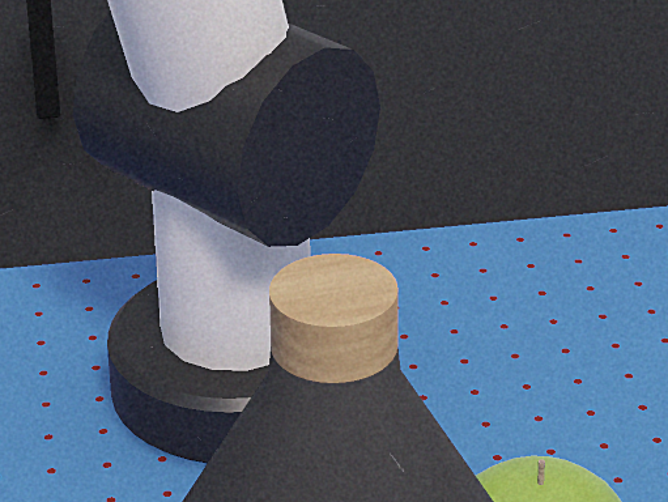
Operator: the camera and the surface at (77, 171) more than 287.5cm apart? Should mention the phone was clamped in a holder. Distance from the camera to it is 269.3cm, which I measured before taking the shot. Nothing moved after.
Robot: no
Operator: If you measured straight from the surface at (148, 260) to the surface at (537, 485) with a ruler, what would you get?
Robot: 29cm
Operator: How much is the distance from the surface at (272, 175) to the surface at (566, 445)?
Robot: 17.2cm
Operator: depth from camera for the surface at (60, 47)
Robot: 294.7cm.
